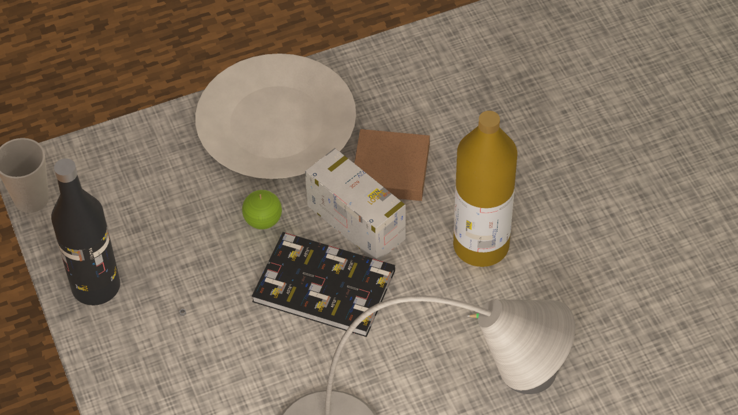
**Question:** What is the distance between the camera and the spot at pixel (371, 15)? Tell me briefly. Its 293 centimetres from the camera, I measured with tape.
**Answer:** According to the information above, 293 centimetres.

